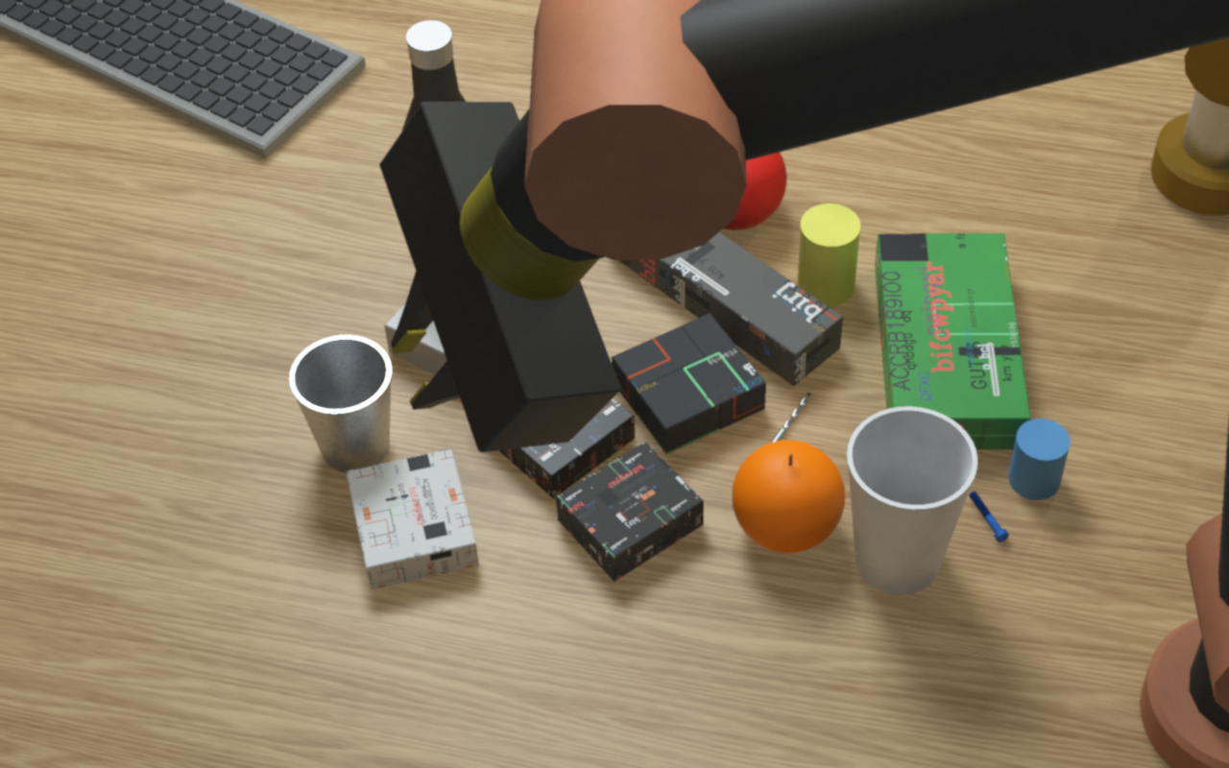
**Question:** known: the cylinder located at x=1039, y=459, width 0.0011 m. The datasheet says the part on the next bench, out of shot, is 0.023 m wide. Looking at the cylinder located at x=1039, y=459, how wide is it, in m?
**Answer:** About 0.03 m, going by the photo. Is 0.0011 m a typo?

